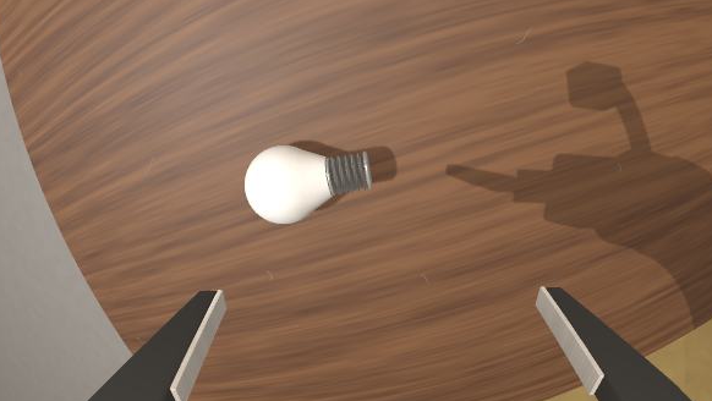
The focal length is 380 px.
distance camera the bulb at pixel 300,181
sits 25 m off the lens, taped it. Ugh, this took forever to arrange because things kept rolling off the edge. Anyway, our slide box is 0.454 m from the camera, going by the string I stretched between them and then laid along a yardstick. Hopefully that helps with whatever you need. 25 m can't be right. It looks like about 0.225 m.
